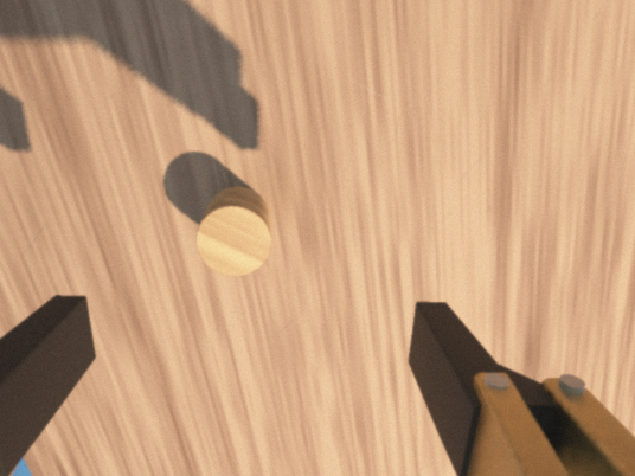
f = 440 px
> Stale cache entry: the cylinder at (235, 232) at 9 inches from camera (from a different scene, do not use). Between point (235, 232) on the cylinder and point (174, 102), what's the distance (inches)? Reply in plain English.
It comes to 2.7 inches.
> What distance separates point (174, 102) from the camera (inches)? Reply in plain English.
Close to 7.9 inches.
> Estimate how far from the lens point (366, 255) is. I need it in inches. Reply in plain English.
About 9.3 inches.
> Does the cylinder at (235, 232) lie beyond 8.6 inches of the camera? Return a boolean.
false
